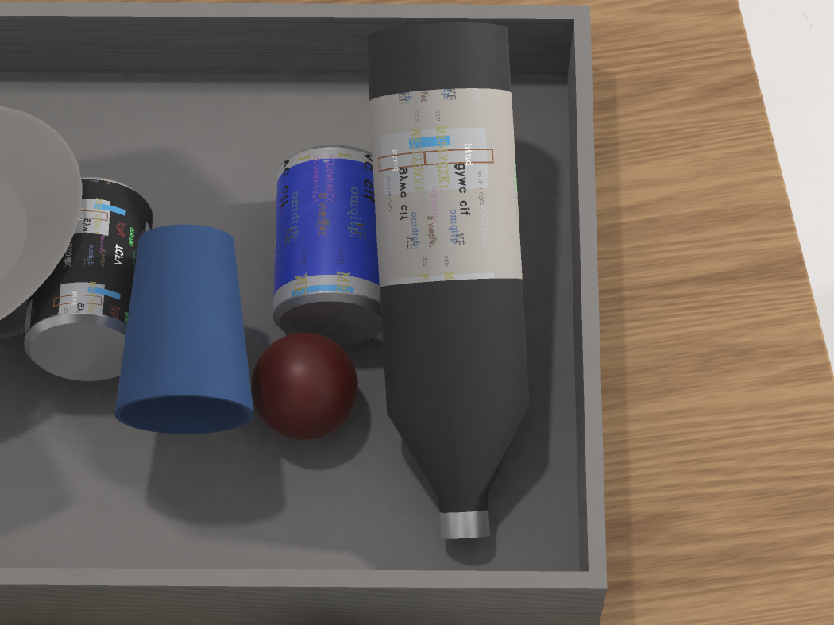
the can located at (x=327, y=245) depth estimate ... 1.62 metres
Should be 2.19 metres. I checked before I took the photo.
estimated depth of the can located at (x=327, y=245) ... 2.19 metres
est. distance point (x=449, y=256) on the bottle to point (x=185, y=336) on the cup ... 0.22 metres
